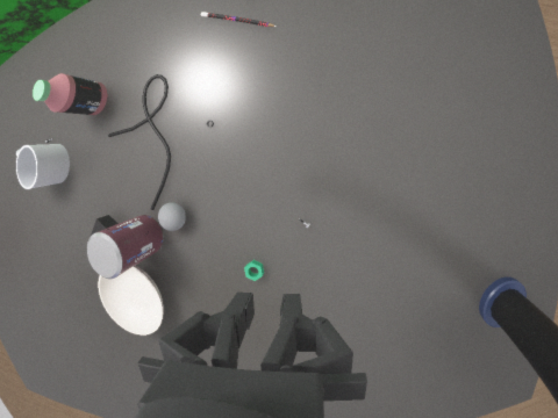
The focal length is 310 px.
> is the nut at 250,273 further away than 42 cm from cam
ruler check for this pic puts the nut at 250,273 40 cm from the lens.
No
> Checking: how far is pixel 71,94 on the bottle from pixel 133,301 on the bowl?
Approximately 33 cm
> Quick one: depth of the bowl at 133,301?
Approximately 45 cm
